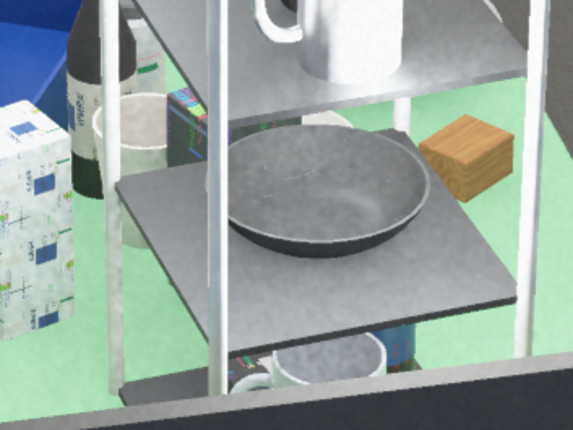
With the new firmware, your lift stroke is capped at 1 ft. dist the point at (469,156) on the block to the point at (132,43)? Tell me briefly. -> ~1 ft
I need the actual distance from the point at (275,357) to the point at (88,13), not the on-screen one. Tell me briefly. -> Roughly 1.5 ft in a straight line.
